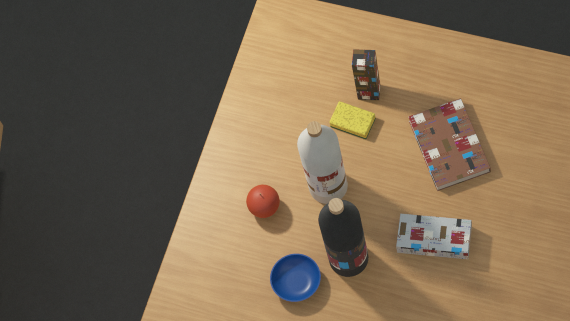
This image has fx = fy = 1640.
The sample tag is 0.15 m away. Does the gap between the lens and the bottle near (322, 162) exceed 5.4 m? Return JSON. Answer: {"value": false}
